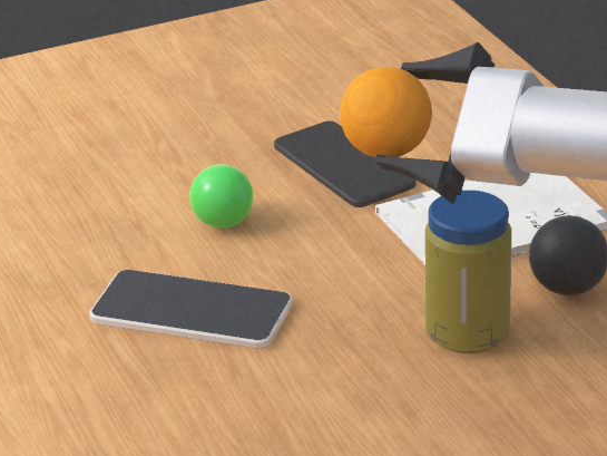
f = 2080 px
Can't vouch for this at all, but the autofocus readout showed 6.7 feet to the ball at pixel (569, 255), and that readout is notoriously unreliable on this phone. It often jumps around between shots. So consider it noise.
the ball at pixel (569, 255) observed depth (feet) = 5.6
